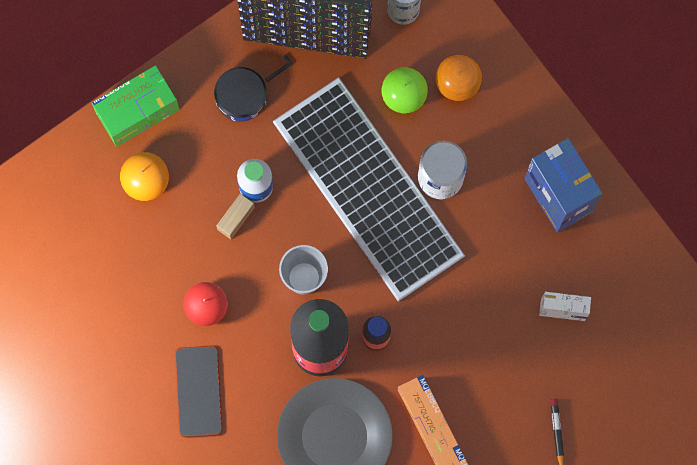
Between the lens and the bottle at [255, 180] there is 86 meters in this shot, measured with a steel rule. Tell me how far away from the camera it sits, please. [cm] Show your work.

86 meters can't be right, so I'll go by the picture.
Real size ≈ 5.4 cm
Edges: (238, 183), (272, 178)
Size in pixels = √((272 − 238)² + (183 − 178)²) = 34 px
Focal length ≈ 2420 px
Depth = focal length × real size / size in pixels = 2420 × 5.4 / 34 = 384.4 cm
